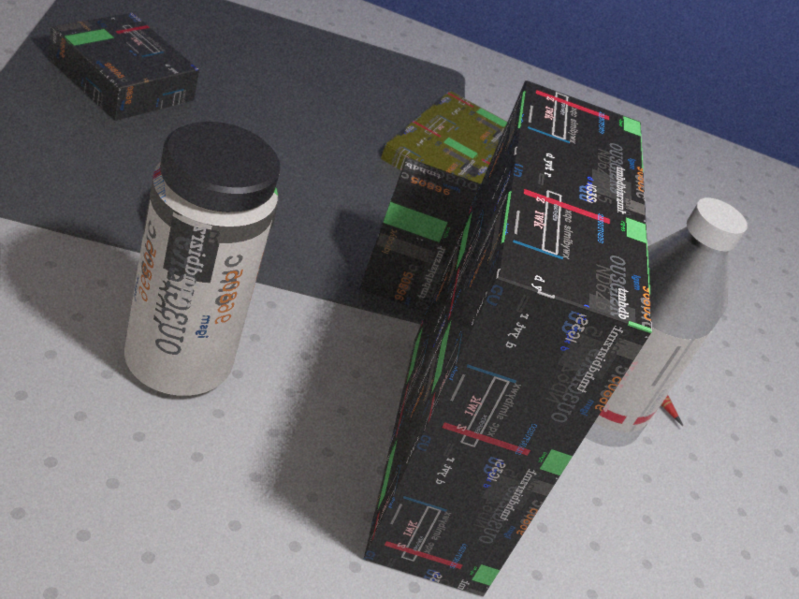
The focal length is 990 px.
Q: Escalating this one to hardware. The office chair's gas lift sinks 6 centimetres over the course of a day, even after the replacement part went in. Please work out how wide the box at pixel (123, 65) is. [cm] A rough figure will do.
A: 9
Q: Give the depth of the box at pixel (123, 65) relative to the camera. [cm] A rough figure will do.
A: 71
